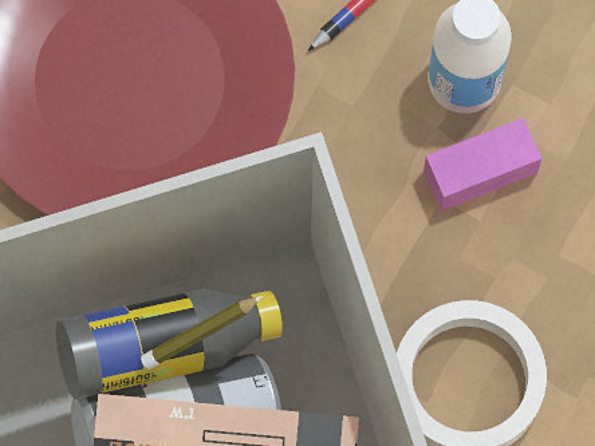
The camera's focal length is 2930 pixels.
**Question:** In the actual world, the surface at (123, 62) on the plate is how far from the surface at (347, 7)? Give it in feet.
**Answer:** 0.5 feet

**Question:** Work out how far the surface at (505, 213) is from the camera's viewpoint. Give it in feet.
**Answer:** 6.4 feet

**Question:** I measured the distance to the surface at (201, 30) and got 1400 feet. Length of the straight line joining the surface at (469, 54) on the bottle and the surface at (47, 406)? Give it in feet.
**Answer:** 1.2 feet

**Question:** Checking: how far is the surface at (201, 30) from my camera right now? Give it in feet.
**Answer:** It looks closer to 6.5 feet, so I'd double-check that 1400 feet.

